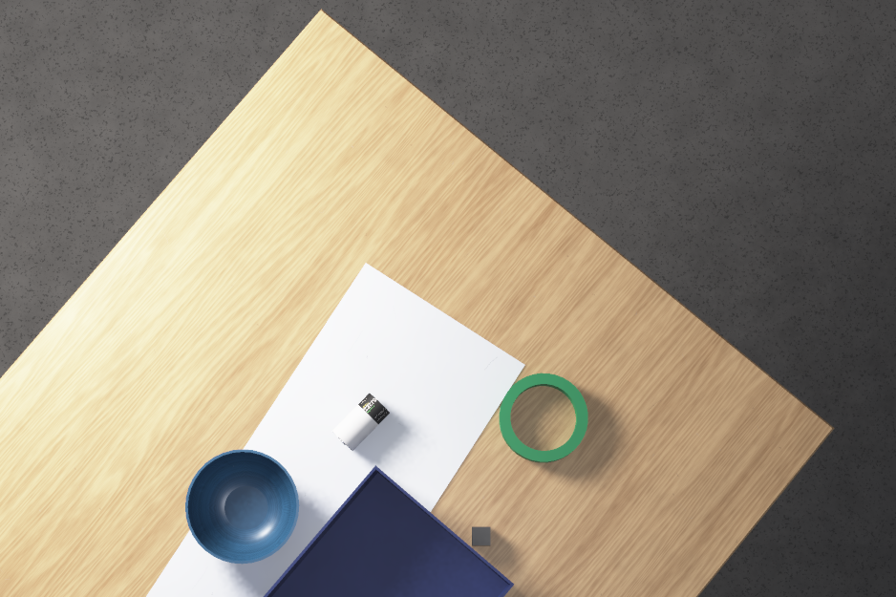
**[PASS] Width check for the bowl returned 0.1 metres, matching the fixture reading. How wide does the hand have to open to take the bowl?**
0.1 metres

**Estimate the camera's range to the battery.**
1.83 metres

